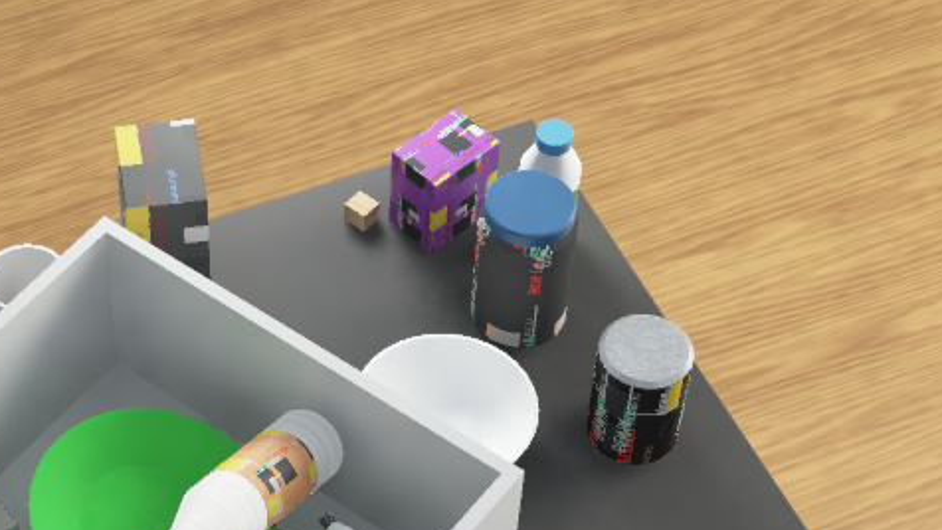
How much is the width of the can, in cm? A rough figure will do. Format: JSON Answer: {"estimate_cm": 7}
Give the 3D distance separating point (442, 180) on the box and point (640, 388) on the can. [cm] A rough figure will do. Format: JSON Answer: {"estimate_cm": 27}
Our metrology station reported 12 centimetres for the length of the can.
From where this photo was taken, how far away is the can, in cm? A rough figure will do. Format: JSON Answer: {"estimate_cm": 181}
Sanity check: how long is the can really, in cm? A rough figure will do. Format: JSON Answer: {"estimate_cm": 12}
